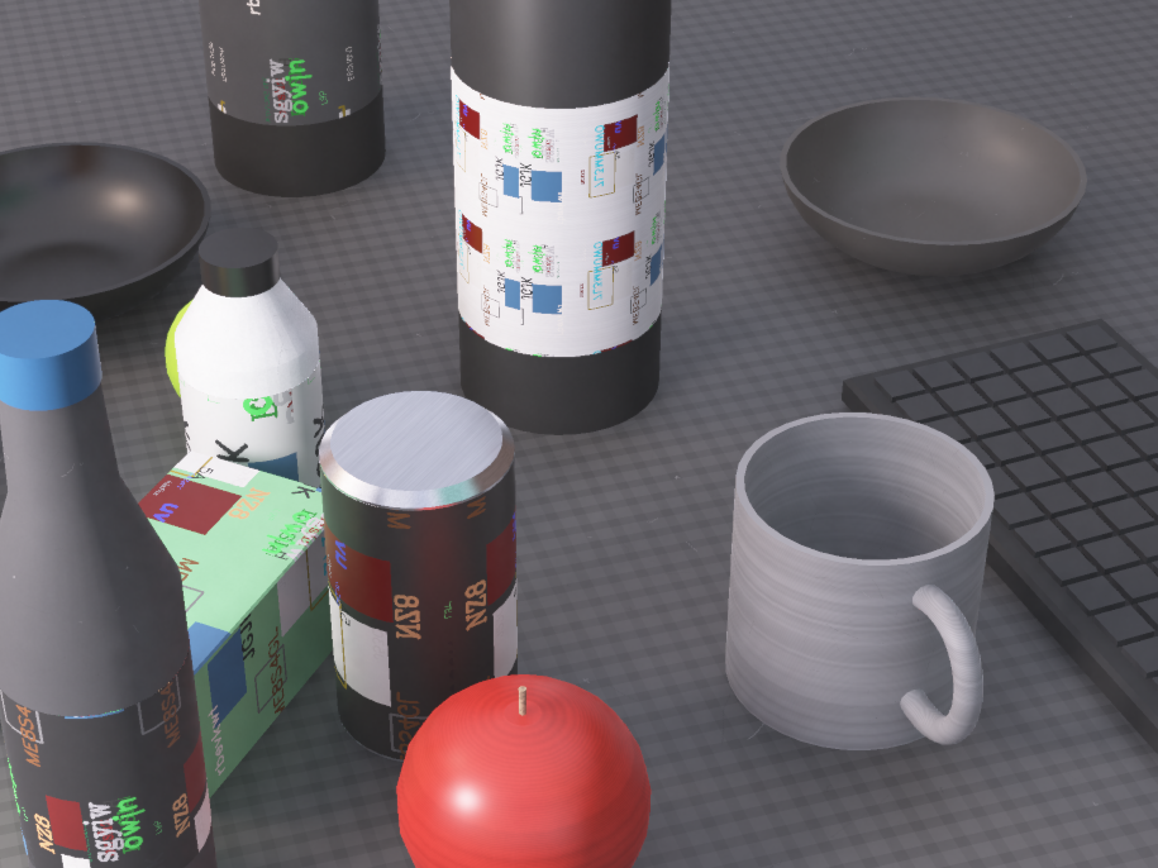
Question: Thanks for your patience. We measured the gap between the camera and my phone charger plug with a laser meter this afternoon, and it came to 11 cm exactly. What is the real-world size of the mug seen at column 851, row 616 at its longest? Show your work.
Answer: Depth ≈ 84.3 cm
Endpoints: (849, 750), (869, 412)
Size in pixels = √((869 − 849)² + (750 − 412)²) = 339 px
Focal length ≈ 2320 px
Physical size = depth × size in pixels ÷ focal length = 84.3 × 339 ÷ 2320 = 12.3 cm
